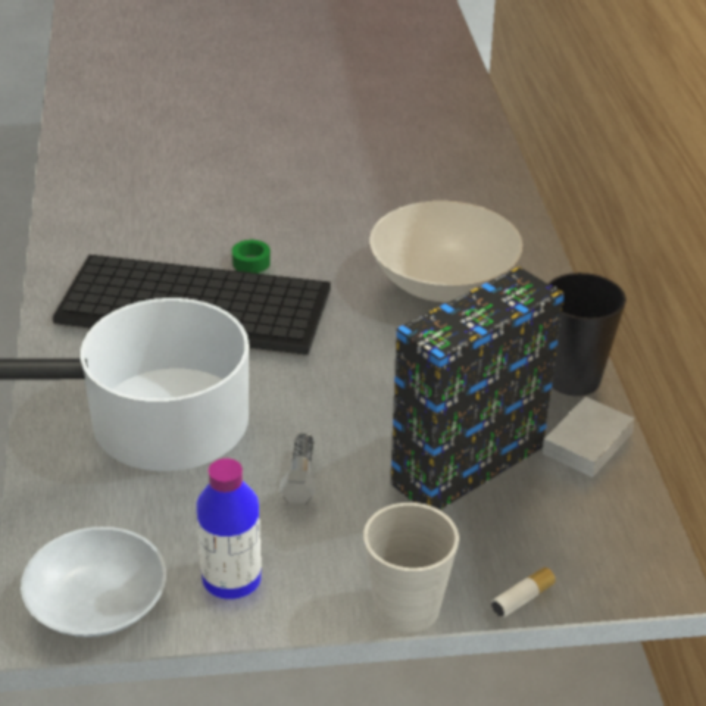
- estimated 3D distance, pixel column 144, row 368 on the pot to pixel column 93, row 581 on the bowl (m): 0.31
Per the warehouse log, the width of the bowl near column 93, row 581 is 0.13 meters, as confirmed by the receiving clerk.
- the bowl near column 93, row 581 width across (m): 0.13
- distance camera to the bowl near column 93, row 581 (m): 1.32
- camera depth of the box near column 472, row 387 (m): 1.32
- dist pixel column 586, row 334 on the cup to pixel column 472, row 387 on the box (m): 0.2
